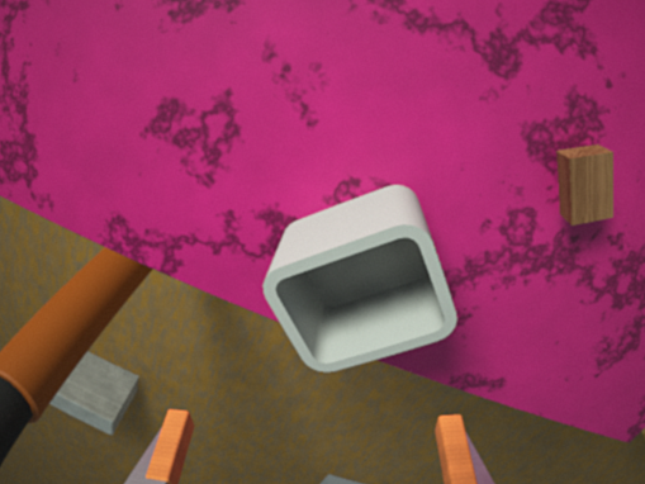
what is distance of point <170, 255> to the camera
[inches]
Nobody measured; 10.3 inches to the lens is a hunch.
12 inches.
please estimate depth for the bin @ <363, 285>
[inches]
11.7 inches.
